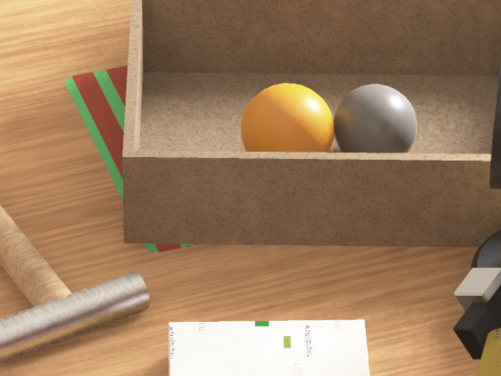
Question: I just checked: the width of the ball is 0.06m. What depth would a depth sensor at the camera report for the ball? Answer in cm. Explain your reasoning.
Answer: True size = 6.0 cm (your figure)
Edge pixels: (333, 119), (415, 119)
Size in pixels = 415 - 333 = 82 px
Focal length: about 3050 px
Distance = focal length * true size / size in pixels = 3050 * 6.0 / 82 = 223.2 cm
